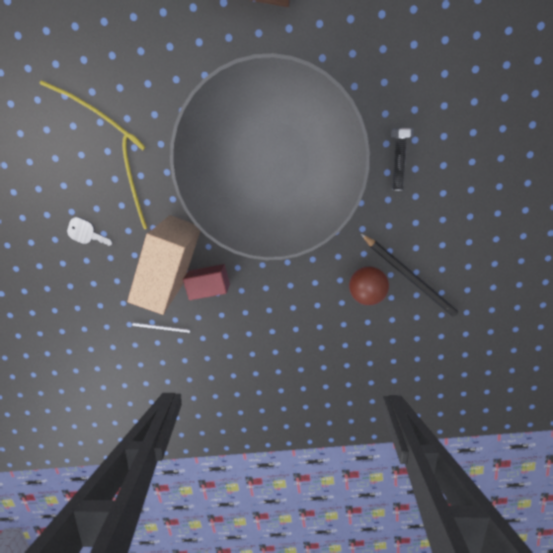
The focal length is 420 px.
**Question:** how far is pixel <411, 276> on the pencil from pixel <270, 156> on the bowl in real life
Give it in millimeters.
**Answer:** About 203 mm.

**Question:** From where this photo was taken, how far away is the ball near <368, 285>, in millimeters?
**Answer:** About 437 mm.

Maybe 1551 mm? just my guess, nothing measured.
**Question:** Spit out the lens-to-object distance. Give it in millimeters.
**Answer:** About 437 mm.

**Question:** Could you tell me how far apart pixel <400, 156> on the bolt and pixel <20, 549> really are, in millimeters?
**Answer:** About 1849 mm.

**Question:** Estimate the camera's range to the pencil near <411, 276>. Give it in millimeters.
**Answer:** About 466 mm.

